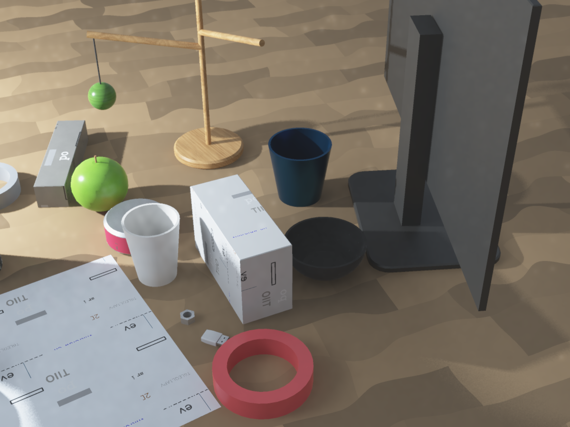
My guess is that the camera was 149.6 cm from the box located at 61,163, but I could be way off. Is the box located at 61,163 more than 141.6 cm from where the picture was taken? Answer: Nope.
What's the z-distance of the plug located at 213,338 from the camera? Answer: 92.8 cm from the camera.
